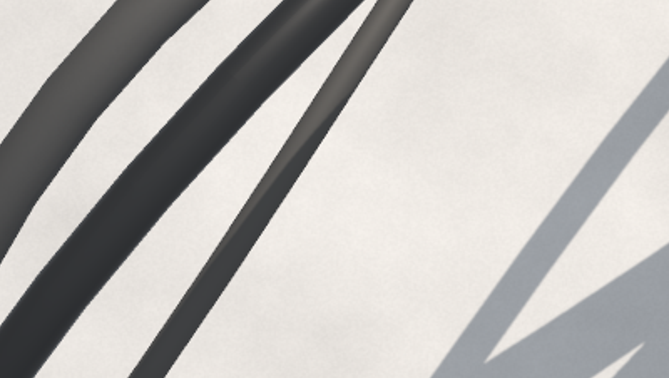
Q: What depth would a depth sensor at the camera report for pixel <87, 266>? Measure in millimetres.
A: about 1034 millimeters
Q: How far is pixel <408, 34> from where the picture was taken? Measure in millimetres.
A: about 1369 millimeters
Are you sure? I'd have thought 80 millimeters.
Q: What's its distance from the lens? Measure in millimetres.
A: about 1369 millimeters
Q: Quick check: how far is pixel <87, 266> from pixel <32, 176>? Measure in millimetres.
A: about 62 millimeters
